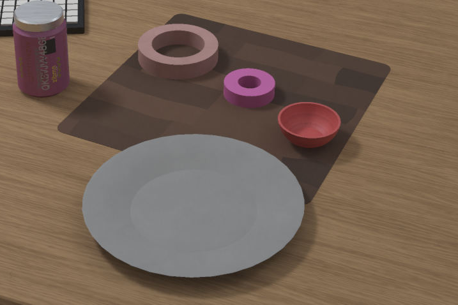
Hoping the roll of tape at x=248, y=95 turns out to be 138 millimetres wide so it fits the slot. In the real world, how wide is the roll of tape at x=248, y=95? 68 millimetres
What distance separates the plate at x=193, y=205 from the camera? 1181 millimetres
